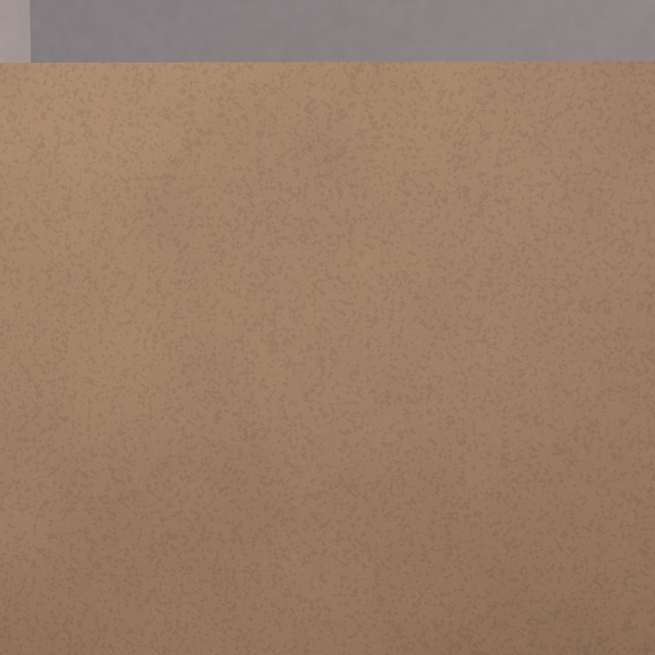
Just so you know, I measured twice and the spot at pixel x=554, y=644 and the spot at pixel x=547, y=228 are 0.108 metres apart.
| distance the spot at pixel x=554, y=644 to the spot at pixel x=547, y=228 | 0.108 metres |
